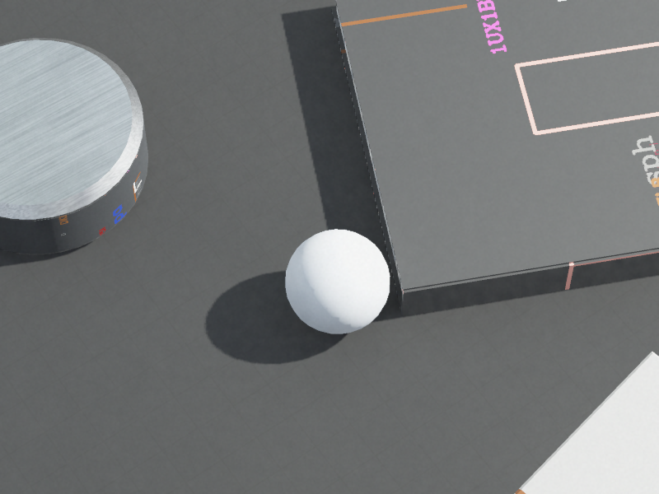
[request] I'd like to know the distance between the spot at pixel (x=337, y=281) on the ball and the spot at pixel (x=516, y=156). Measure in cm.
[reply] 9.9
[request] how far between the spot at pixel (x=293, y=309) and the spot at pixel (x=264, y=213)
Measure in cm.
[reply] 5.7
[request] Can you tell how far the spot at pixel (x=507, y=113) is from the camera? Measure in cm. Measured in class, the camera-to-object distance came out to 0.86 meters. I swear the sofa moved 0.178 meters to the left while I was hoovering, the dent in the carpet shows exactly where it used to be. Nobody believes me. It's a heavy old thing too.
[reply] 86
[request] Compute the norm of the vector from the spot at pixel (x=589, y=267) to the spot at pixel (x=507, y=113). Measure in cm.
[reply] 7.4
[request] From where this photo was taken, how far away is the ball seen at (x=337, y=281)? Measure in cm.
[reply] 80.1
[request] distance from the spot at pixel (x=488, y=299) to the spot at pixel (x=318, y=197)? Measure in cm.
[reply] 8.2
